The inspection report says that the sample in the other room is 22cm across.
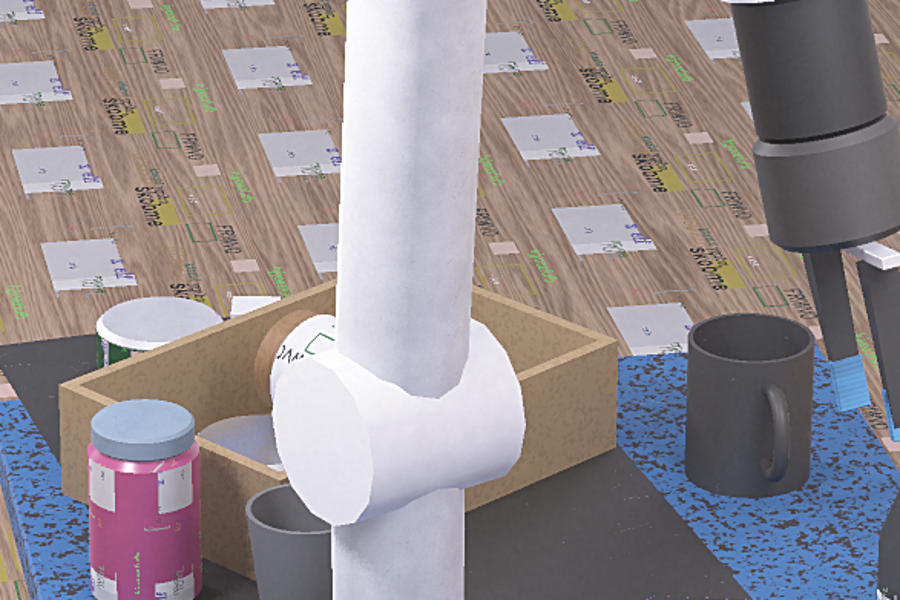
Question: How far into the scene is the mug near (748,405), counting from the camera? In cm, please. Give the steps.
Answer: Actual size ≈ 7.8 cm
Opposite edges: (687, 404), (811, 407)
Size in the image = √((811 - 687)² + (407 - 404)²) = 124 px
Focal length ≈ 5060 px
Distance from the camera = focal length · actual size / size in the image = 5060 · 7.8 / 124 = 318.3 cm
